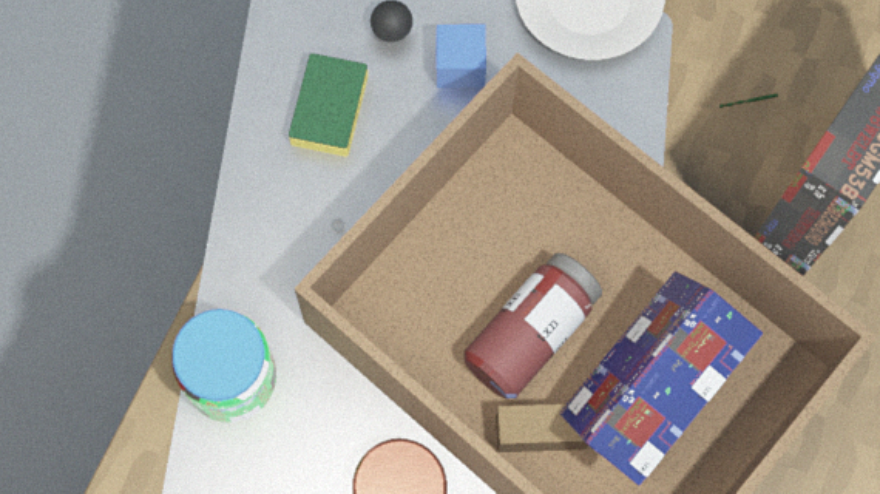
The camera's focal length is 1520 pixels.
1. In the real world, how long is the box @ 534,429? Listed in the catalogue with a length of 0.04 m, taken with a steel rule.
It's 0.04 m long.
